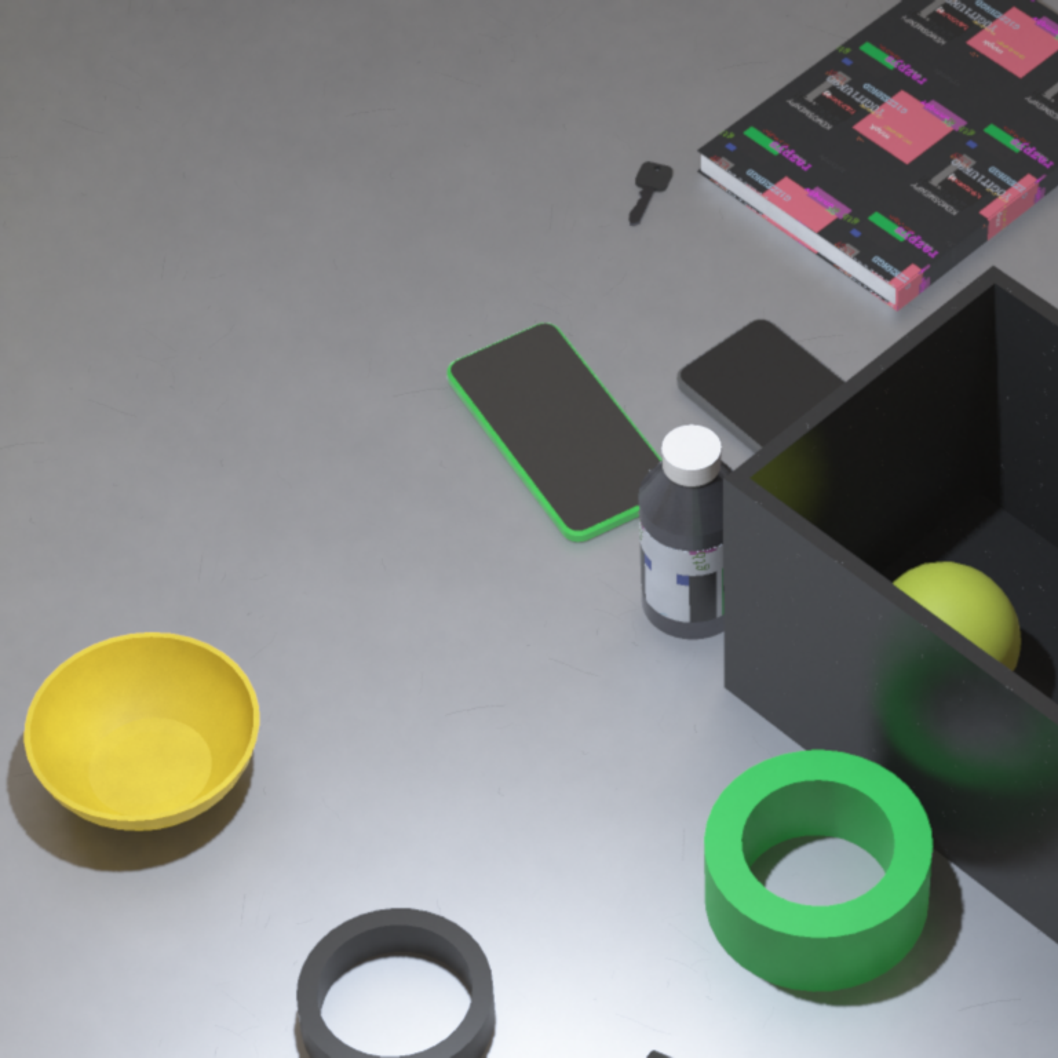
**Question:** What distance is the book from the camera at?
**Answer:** It's about 2.34 metres away.

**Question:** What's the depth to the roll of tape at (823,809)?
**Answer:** Looks like 2.03 metres.

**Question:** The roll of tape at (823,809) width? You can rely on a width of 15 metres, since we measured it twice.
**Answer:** Roughly 0.11 metres. The 15 metres figure must have the wrong number or unit.

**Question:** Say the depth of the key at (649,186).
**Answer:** Maybe 2.33 metres.

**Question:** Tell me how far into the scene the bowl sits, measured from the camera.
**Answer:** About 2.08 metres from the camera.

